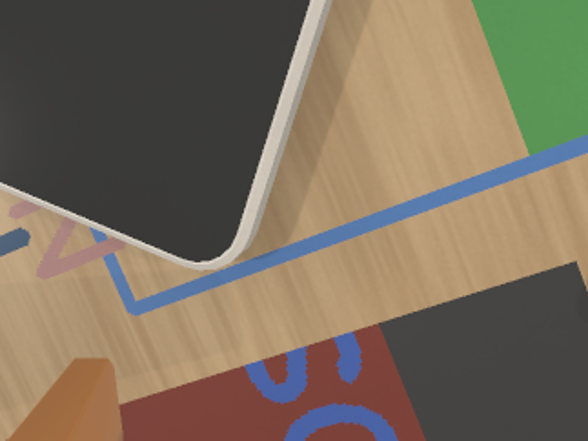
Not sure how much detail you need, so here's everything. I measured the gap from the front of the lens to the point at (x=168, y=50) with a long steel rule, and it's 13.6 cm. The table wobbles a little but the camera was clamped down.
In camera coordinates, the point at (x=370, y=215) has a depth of 14.1 cm.
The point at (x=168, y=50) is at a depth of 13.6 cm.
